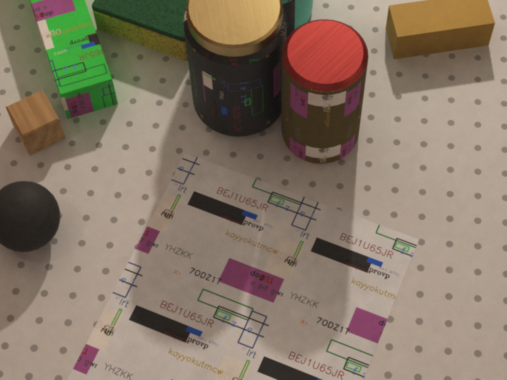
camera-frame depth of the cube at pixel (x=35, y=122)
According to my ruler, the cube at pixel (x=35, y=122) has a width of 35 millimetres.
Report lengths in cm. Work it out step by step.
Real size = 3.5 cm (your figure)
Edge pixels: (16, 131), (55, 113)
Size in the image = √((55 - 16)² + (131 - 113)²) = 43 px
Focal length ≈ 1150 px
Distance = focal length × real size / size in the image = 1150 × 3.5 / 43 = 93.6 cm
